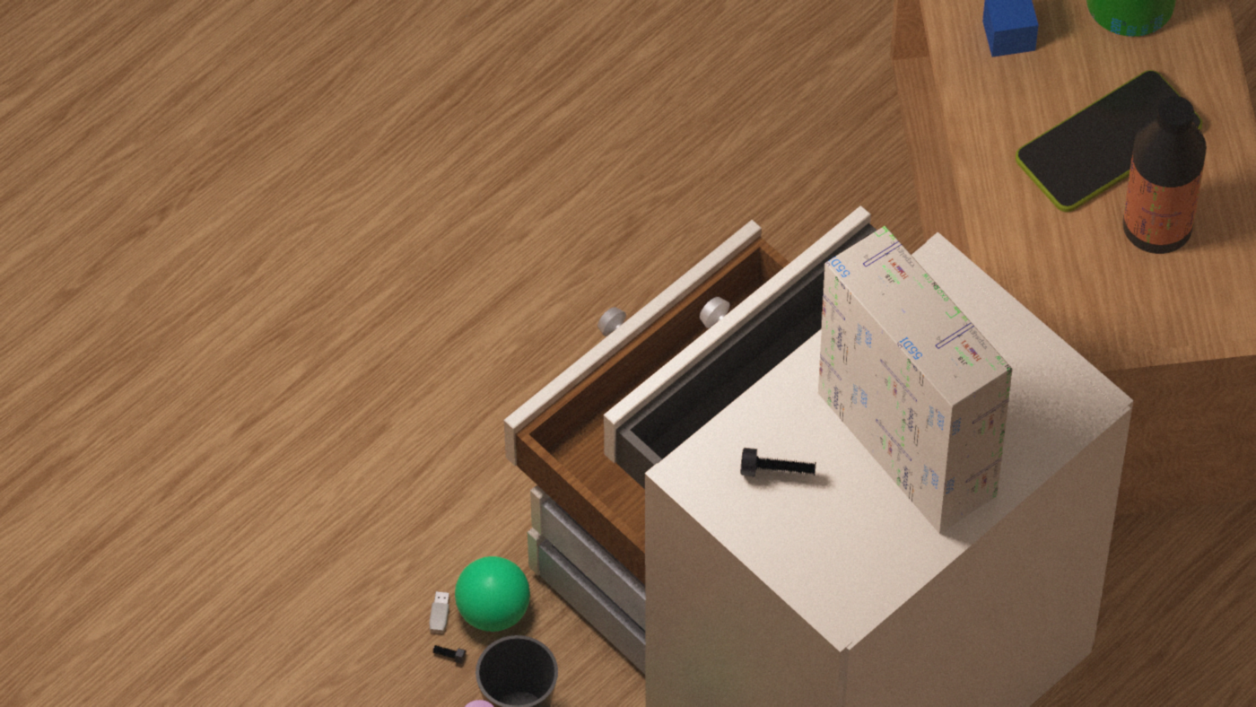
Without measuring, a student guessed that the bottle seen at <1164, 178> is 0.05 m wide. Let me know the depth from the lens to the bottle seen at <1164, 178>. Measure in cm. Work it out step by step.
True size ≈ 6.0 cm
Edge pixels: (1131, 169), (1201, 180)
Size in the image = √((1201 - 1131)² + (180 - 169)²) = 71 px
Focal length ≈ 4990 px
Distance = focal length · true size / size in the image = 4990 · 6.0 / 71 = 421.7 cm
